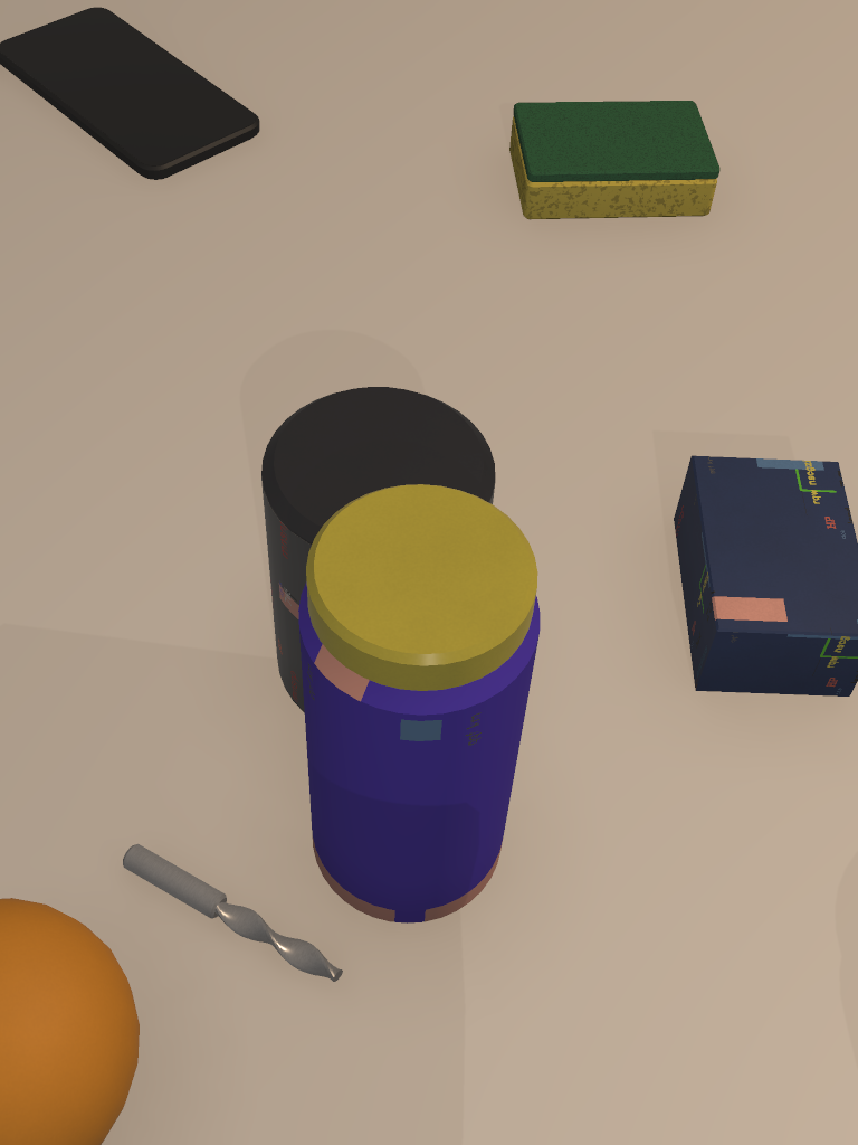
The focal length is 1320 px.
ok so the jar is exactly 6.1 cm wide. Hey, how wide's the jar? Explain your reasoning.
Physical size = 6.1 cm (your figure)
There's nothing to calculate: the width is 6.1 cm.
